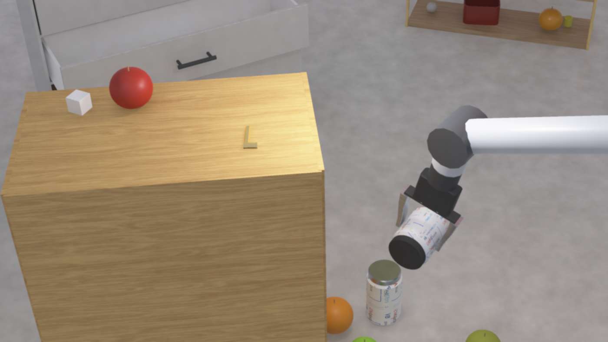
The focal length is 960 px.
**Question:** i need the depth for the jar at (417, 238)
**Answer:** 1.8 m.

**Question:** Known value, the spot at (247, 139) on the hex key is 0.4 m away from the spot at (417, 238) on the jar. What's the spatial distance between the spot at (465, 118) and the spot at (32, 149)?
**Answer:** 0.7 m.

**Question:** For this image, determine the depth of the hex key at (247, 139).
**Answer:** 1.5 m.

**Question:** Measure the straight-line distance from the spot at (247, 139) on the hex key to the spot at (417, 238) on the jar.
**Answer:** 0.4 m.

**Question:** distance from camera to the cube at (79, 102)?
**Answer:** 1.6 m.

